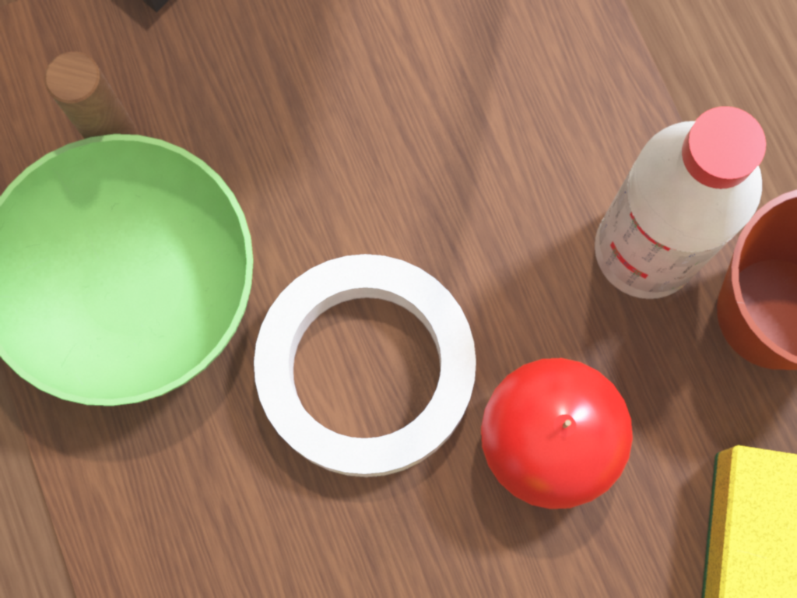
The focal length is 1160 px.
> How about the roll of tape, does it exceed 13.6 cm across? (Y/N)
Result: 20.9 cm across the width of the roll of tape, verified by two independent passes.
Y.
